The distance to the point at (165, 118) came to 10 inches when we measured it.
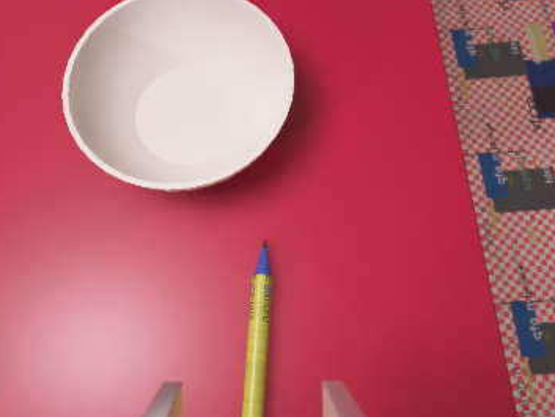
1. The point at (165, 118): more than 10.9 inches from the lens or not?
no
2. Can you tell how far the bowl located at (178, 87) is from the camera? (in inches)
10.2
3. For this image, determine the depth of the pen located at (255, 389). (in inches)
8.2
